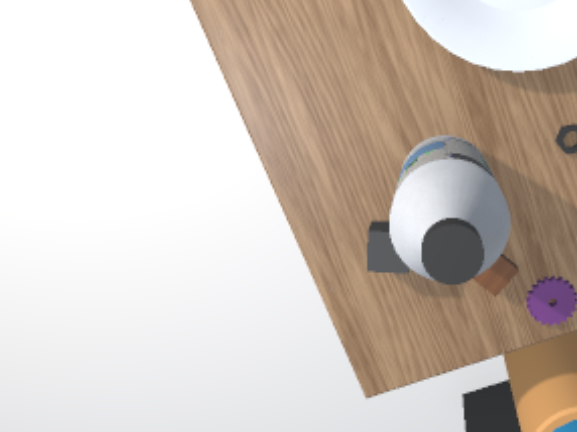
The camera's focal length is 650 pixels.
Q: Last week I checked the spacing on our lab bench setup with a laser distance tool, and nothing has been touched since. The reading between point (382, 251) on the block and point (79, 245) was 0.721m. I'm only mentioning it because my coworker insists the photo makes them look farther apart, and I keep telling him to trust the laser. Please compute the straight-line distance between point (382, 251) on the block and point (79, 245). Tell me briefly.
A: Based on your figure, 0.721m.
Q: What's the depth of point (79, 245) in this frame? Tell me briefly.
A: Depth: 1.011m.
